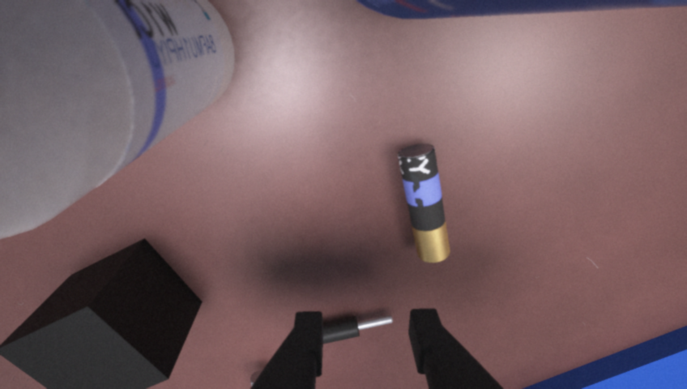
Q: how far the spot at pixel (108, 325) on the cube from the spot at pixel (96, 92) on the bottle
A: That's roughly 105 millimeters.
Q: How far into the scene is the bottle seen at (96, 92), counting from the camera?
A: Approximately 49 millimeters.
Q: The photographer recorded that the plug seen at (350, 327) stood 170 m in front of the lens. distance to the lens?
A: Roughly 173 millimeters. The 170 m figure must have the wrong number or unit.
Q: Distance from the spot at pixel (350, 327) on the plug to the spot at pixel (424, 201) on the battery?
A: Approximately 78 millimeters.
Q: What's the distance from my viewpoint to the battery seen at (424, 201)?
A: It's about 138 millimeters away.
